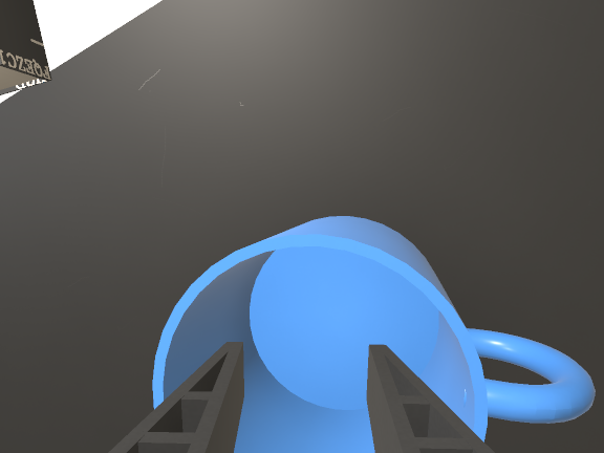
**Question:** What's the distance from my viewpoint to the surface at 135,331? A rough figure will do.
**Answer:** 23 centimetres.

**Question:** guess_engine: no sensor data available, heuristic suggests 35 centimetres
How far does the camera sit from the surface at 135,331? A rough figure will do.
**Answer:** 23 centimetres.

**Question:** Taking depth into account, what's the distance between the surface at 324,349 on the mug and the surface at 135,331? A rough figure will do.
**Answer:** 9 centimetres.

